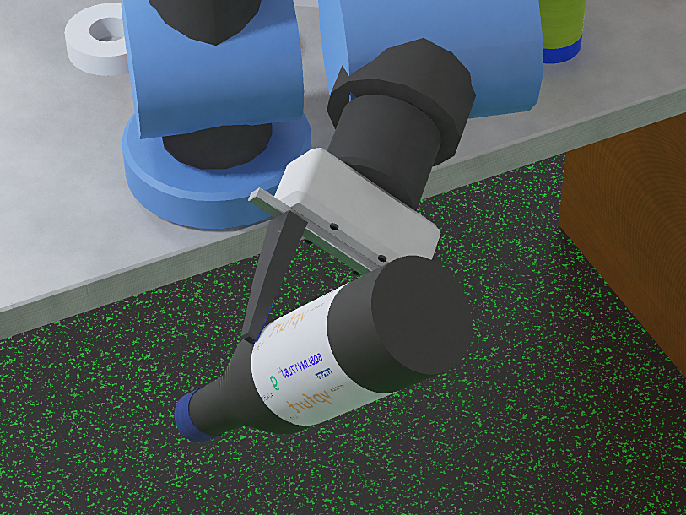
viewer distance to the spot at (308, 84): 144 cm
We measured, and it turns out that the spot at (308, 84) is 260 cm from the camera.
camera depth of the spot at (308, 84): 260 cm
